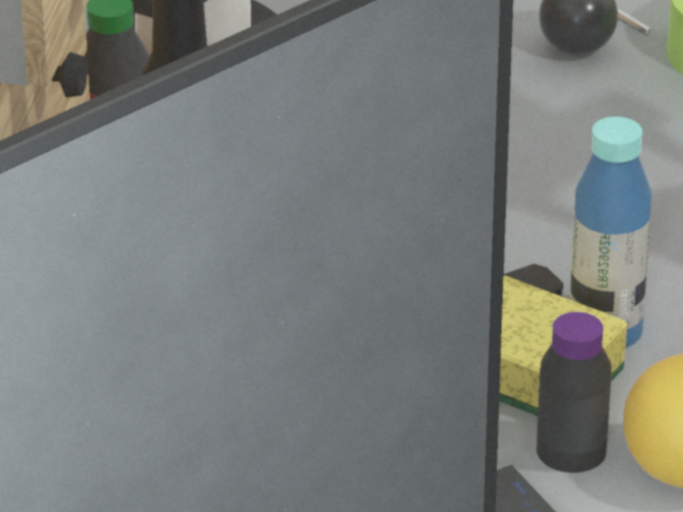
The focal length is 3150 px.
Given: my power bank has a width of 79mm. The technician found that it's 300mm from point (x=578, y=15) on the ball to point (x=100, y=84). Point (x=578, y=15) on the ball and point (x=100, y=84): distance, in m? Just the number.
0.3

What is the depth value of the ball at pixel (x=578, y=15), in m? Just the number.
1.82

